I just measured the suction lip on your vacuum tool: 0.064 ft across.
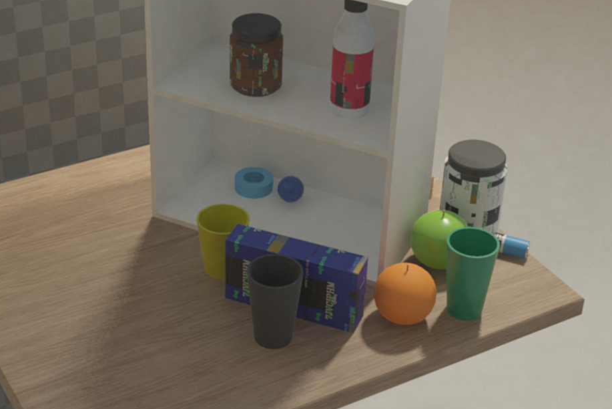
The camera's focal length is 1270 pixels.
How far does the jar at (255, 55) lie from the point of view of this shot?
5.5 ft
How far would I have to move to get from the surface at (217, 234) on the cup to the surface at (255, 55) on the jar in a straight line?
0.8 ft
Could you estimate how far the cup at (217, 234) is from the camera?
5.5 ft
